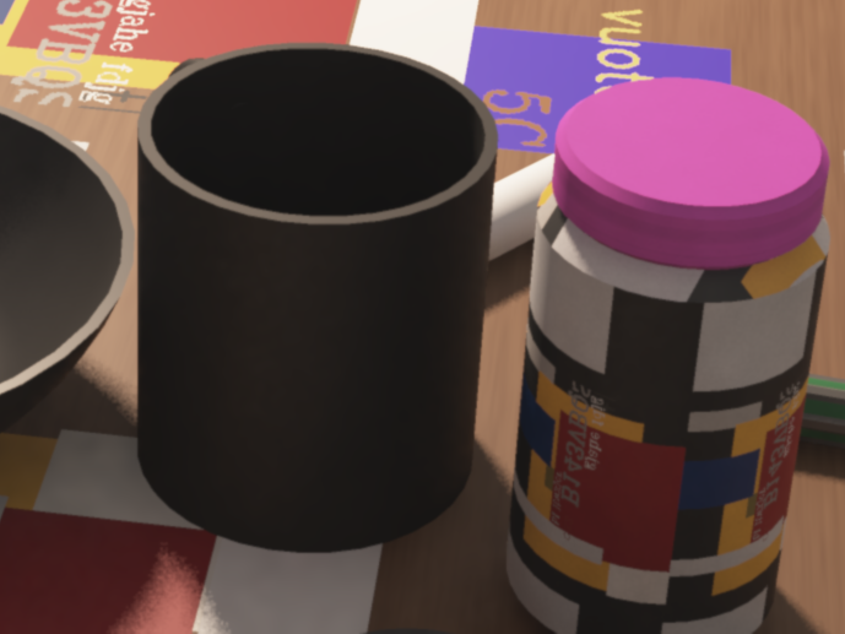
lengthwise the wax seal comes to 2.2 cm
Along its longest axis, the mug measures 12.1 cm.
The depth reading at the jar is 54.6 cm.
